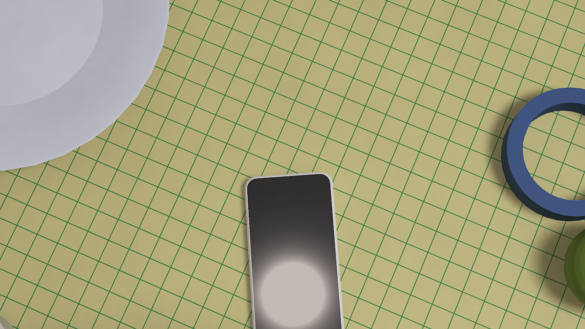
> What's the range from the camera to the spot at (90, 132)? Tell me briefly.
769 millimetres or so.
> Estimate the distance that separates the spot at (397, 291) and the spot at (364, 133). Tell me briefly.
roughly 126 millimetres
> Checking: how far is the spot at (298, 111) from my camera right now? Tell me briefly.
Maybe 792 millimetres.
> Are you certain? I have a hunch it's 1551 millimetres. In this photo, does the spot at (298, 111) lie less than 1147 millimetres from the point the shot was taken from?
yes
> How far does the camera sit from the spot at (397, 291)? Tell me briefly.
I'd estimate 761 millimetres.
